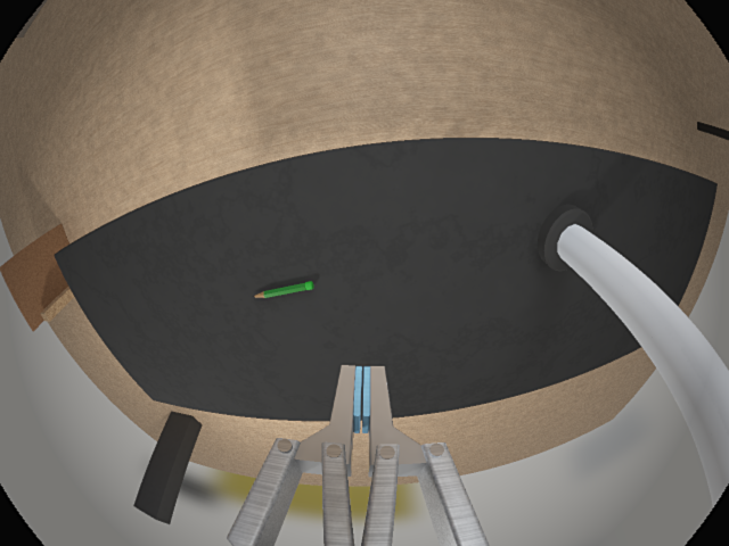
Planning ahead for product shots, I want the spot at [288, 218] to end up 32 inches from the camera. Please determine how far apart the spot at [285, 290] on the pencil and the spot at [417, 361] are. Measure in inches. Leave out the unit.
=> 9.1
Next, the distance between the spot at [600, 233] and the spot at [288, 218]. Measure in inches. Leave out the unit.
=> 17.1
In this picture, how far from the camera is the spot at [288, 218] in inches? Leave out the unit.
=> 10.8
